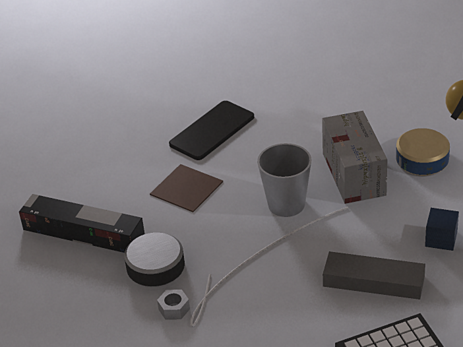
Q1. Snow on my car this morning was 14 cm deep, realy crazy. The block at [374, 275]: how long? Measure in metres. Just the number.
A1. 0.14

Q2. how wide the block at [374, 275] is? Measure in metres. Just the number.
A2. 0.05

